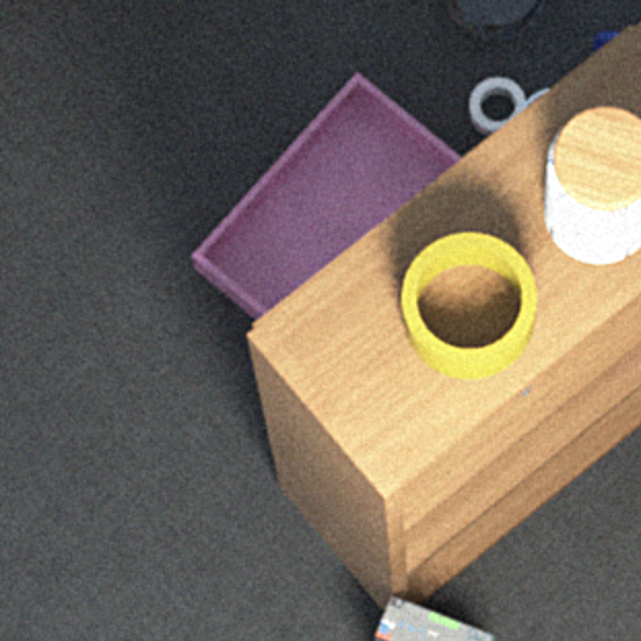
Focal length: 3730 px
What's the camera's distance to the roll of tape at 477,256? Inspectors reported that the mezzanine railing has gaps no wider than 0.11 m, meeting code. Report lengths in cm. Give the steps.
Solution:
True size ≈ 9.4 cm
Edge pixels: (402, 306), (534, 306)
Apparent size = 534 - 402 = 132 px
Distance = focal length × true size / apparent size = 3730 × 9.4 / 132 = 265.6 cm
